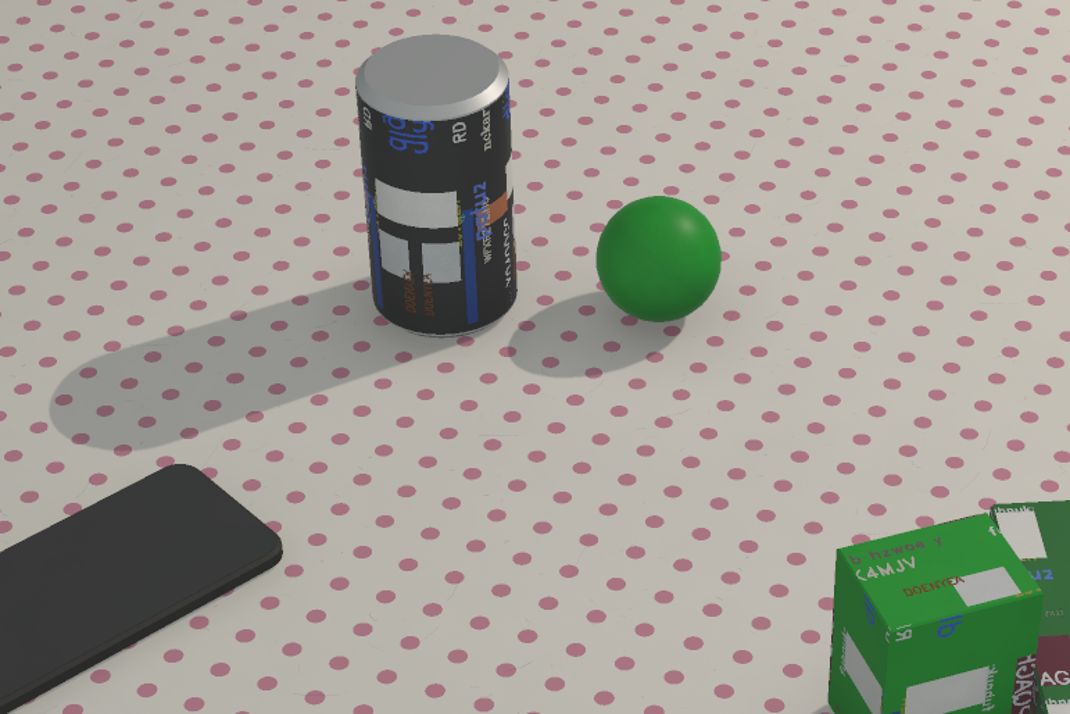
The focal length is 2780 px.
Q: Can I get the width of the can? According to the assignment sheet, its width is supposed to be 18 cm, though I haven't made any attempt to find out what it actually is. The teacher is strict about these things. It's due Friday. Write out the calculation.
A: Depth ≈ 121.1 cm
Edge pixels: (364, 189), (512, 182)
Size in the image = √((512 − 364)² + (189 − 182)²) = 148 px
Actual size = depth × size in the image / focal length = 121.1 × 148 / 2780 = 6.4 cm
